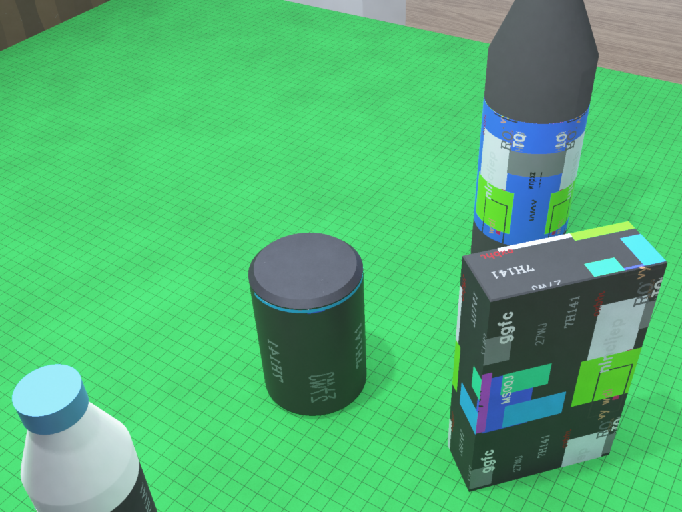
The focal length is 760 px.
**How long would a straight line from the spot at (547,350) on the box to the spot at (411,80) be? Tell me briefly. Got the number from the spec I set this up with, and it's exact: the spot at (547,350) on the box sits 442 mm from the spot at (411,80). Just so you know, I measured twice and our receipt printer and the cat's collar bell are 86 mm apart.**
442 mm

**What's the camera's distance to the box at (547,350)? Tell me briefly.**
317 mm.

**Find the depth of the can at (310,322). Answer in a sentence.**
The camera is 362 mm from the can at (310,322).

